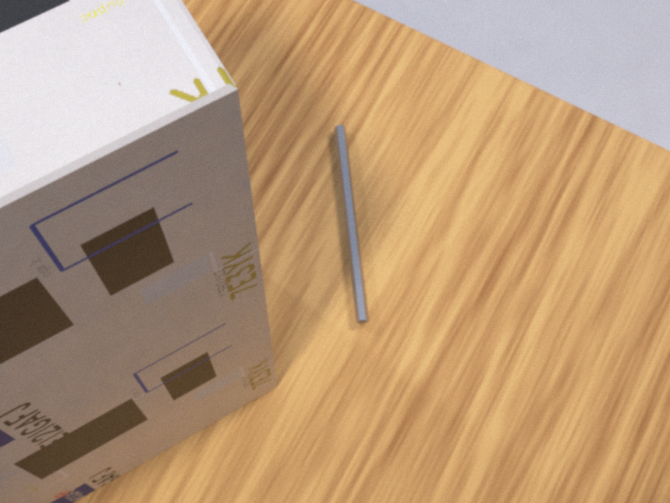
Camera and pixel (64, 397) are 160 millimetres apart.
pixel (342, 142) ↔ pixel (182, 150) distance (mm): 151
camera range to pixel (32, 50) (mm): 106
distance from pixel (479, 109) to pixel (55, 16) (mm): 175
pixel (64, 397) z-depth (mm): 160
